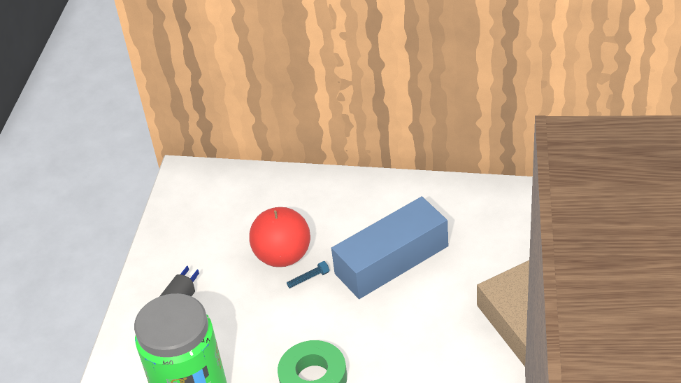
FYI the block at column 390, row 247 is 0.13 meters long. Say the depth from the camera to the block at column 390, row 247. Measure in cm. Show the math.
Physical span ≈ 13.0 cm, as given
Opposite edges: (338, 277), (442, 215)
Span in pixels = sqrt((442 - 338)^2 + (277 - 215)^2) = 121 px
Focal length ≈ 1250 px
Depth = focal length * physical span / span in pixels = 1250 * 13.0 / 121 = 134.3 cm
